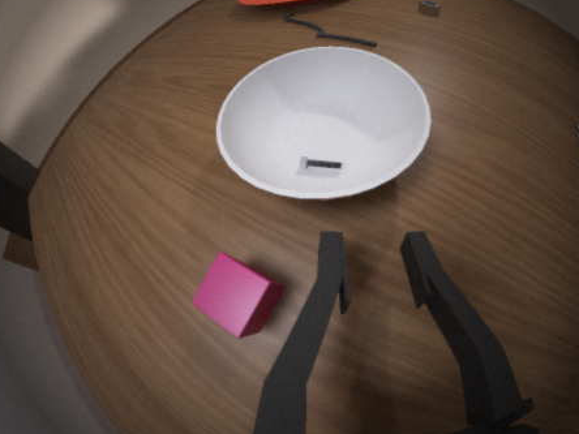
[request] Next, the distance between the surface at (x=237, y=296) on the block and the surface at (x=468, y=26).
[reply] about 44.9 centimeters
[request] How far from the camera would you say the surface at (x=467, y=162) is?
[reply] about 13.8 centimeters
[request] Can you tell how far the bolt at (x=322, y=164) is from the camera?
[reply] about 15.2 centimeters
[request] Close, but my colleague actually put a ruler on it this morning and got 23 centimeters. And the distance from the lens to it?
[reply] 23 centimeters
